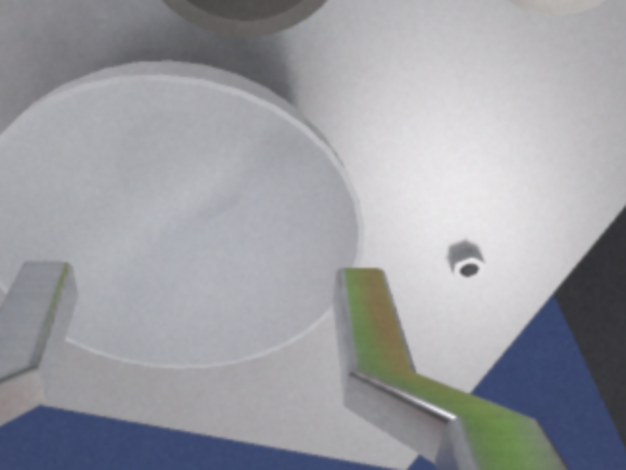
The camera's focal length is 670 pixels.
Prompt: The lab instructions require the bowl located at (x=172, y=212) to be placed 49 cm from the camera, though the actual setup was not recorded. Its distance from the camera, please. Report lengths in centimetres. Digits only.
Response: 41.2

